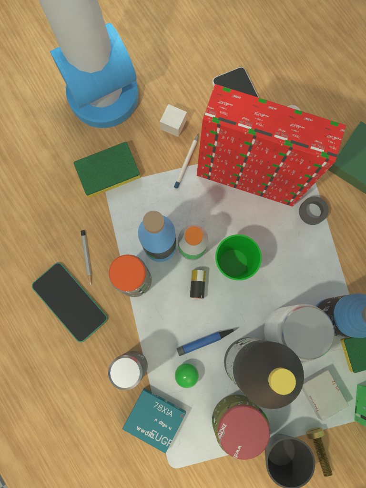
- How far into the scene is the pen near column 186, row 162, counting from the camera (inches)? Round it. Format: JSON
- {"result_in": 38}
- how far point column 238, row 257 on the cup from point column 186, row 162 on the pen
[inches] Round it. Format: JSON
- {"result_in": 8}
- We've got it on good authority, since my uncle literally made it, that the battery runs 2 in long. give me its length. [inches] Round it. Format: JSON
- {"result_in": 2}
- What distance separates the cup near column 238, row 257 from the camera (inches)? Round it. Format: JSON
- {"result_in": 37}
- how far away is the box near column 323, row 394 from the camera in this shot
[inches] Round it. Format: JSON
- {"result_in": 34}
